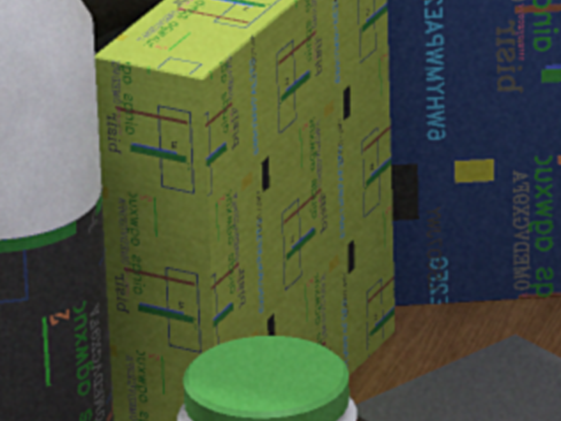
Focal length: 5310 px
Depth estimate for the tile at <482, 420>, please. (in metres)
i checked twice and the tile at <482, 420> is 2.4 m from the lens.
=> It's 2.4 m, as stated.
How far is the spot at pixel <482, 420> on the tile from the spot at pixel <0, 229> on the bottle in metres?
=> Straight line: 0.27 m.
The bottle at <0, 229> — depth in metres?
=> 2.25 m from the camera.
